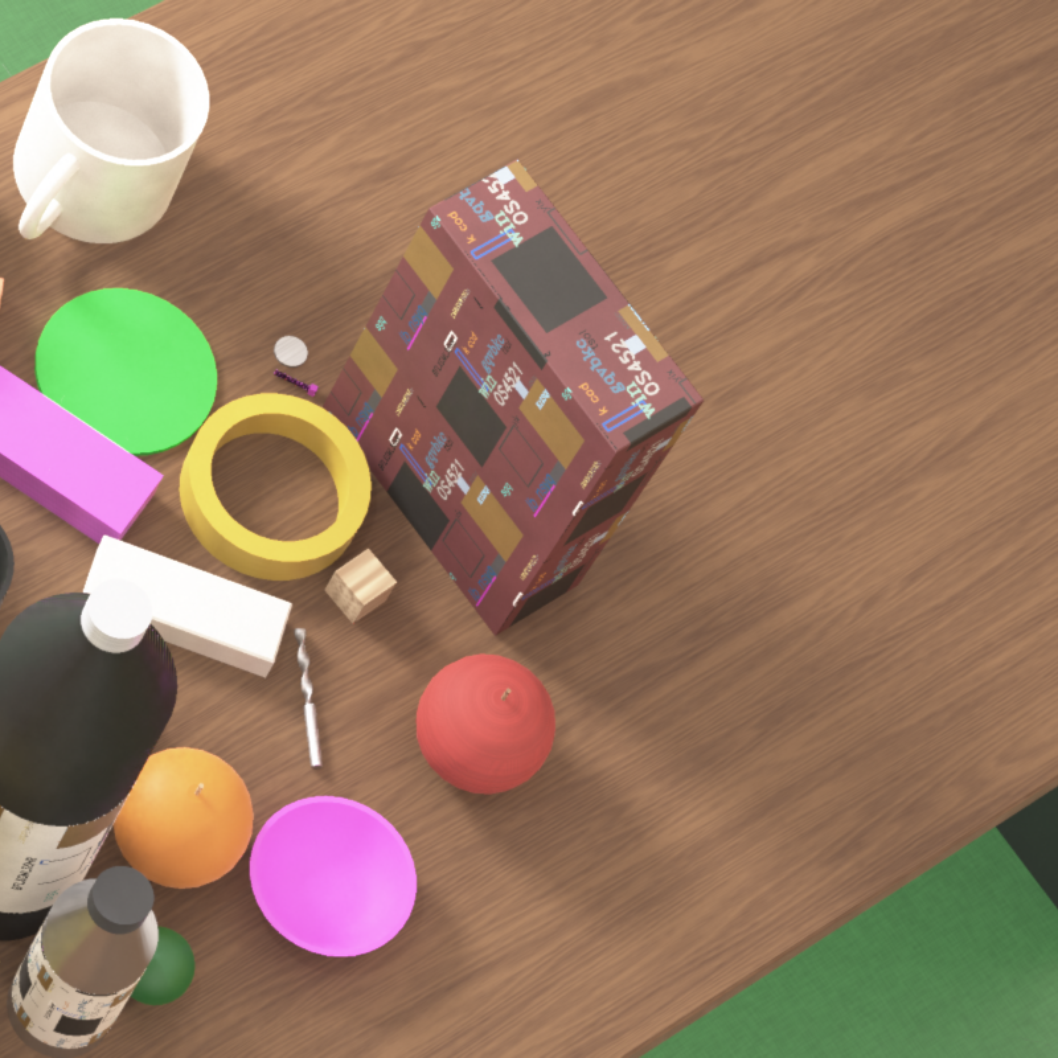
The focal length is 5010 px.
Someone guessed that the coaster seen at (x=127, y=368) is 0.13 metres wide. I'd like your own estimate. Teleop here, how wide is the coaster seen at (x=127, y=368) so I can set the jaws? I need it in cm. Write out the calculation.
Distance from the camera ≈ 269.0 cm
Edges: (55, 314), (206, 416)
Apparent span = √((206 - 55)² + (416 - 314)²) = 182 px
Real span = distance from the camera × apparent span / focal length = 269.0 × 182 / 5010 = 9.8 cm
